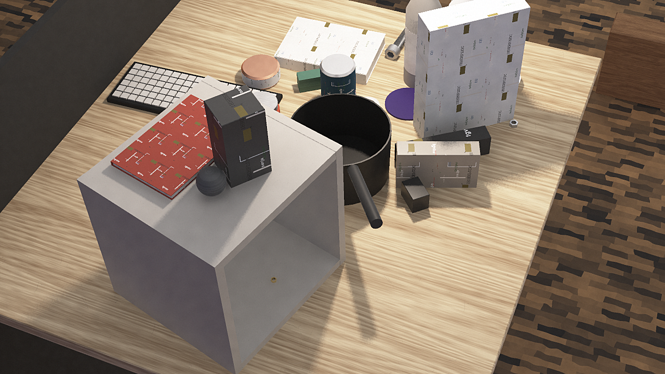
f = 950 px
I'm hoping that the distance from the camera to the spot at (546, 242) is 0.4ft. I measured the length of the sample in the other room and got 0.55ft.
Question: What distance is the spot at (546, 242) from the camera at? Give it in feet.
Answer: Roughly 9.6ft from the viewpoint.

